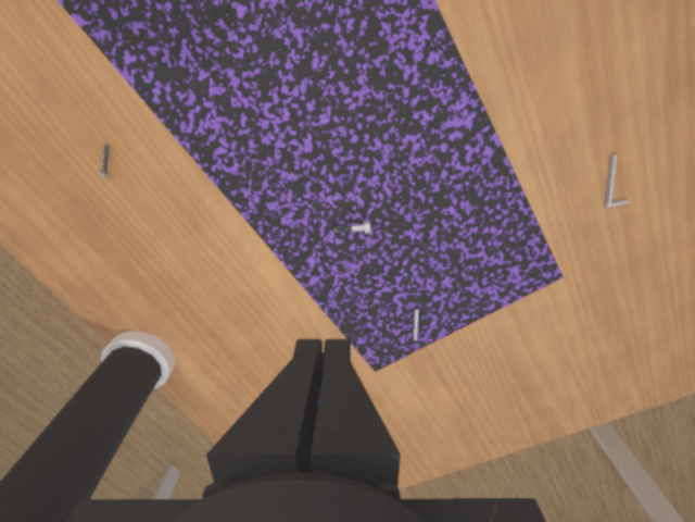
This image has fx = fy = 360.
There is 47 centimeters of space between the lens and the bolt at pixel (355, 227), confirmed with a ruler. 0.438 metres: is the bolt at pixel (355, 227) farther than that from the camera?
yes
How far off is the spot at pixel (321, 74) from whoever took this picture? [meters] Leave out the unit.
0.401
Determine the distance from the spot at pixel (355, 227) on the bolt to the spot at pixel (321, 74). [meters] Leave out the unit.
0.183
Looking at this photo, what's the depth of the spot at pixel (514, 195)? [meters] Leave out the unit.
0.464
